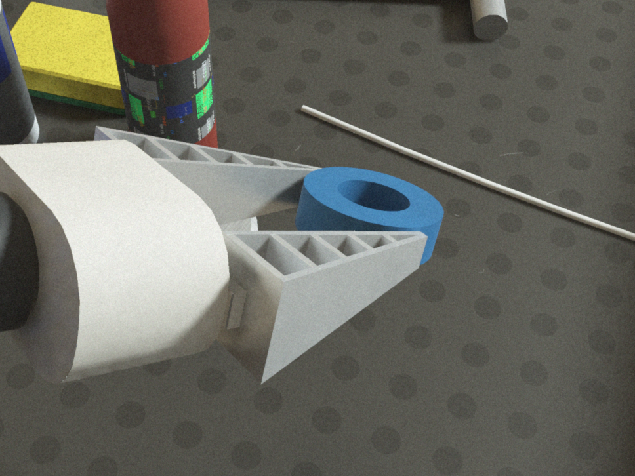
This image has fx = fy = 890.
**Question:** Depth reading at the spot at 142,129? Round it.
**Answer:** The spot at 142,129 has a depth from the camera of 58 cm.

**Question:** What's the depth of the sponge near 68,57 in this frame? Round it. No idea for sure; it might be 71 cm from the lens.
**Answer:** The depth of the sponge near 68,57 is 65 cm.

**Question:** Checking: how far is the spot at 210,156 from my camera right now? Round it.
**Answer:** The camera is separated from the spot at 210,156 by 38 cm.

